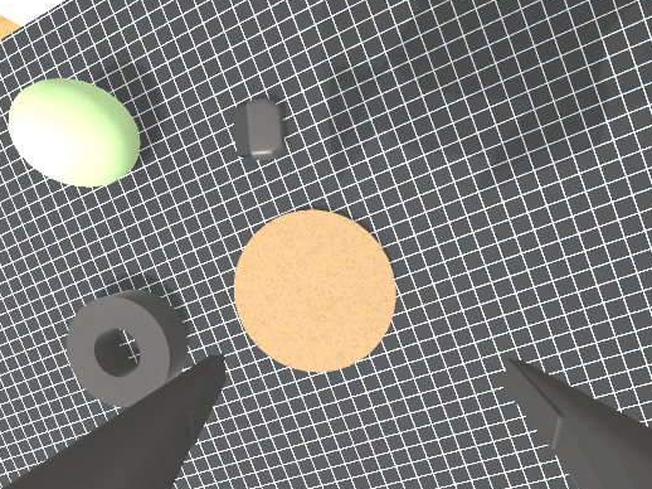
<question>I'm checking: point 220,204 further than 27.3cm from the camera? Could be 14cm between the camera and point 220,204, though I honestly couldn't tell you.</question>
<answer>No.</answer>
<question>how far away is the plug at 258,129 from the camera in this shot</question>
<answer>18.4cm.</answer>
